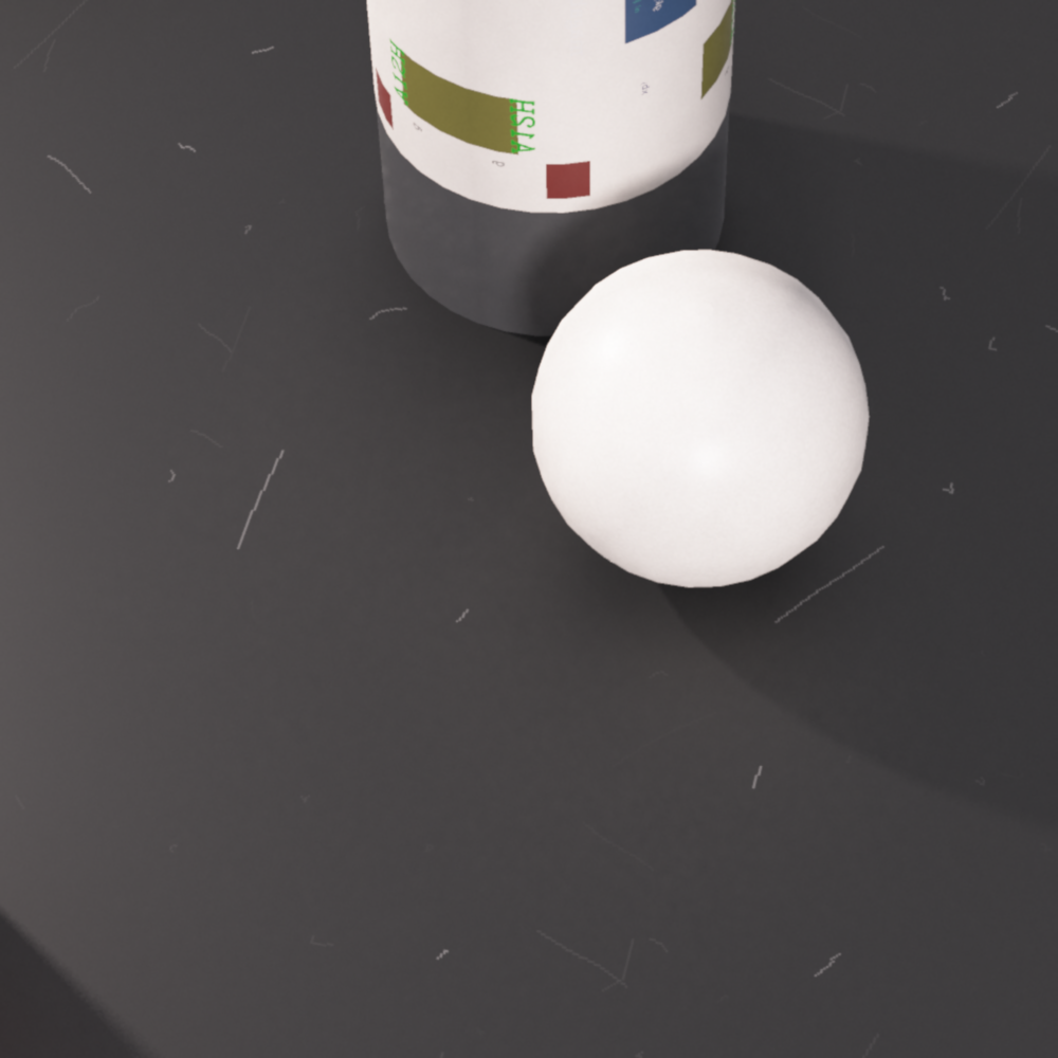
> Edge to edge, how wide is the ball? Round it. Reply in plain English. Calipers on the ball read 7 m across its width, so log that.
It looks closer to 7 centimetres, so I'd double-check that 7 m.
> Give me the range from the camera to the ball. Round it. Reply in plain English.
About 57 centimetres.
